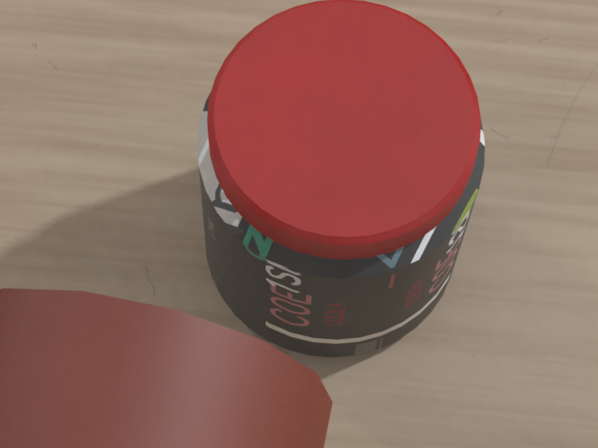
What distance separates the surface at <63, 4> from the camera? Maybe 61.2 cm.
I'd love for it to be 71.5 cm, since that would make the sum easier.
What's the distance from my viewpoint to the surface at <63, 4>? 61.2 cm, roughly.
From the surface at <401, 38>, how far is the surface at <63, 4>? ~17.4 cm
